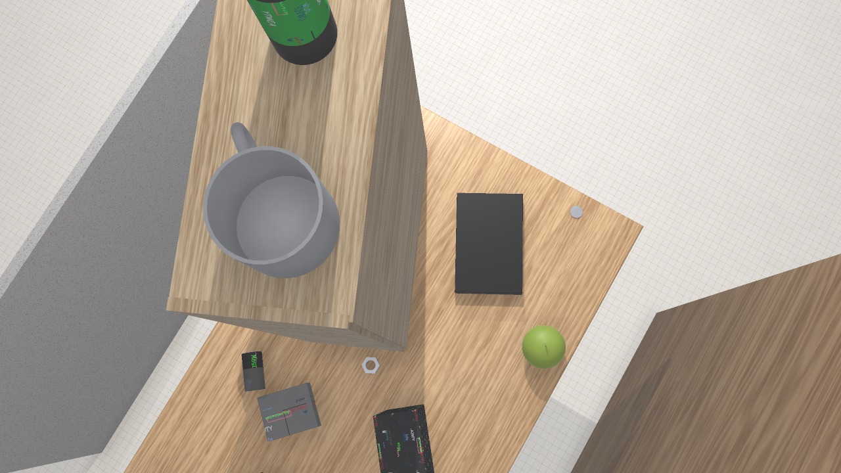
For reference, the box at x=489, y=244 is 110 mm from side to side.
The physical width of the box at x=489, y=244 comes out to 110 mm.
